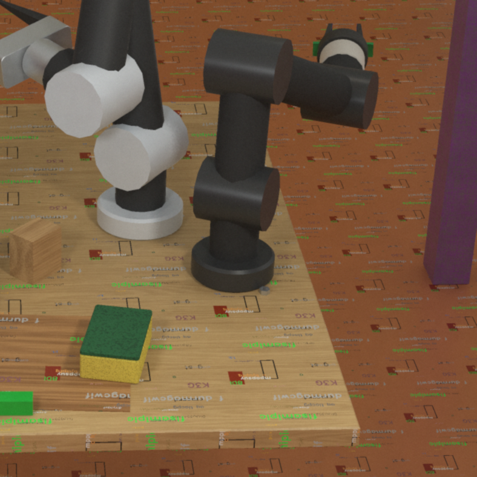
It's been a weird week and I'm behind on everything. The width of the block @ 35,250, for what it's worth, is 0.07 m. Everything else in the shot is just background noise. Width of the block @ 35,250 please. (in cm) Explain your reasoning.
True span: about 7.0 cm (as stated)
So the width is 7.0 cm.
